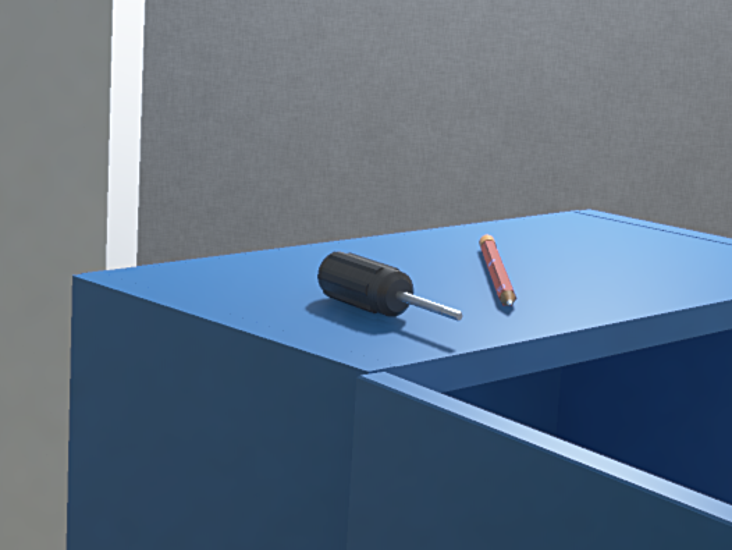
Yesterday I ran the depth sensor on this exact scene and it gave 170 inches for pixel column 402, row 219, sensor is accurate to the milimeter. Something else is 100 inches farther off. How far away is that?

270 inches.

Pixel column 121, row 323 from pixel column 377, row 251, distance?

8.3 inches.

